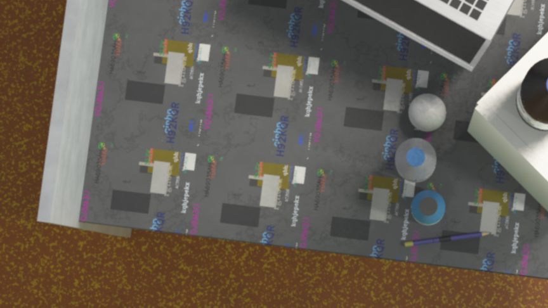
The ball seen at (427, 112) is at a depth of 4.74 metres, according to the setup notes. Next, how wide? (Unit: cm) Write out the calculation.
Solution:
Depth = 474.0 cm, as given
Endpoints: (408, 112), (445, 112)
Apparent span = 445 - 408 = 37 px
Focal length ≈ 2590 px
True span = depth · apparent span / focal length = 474.0 · 37 / 2590 = 6.8 cm
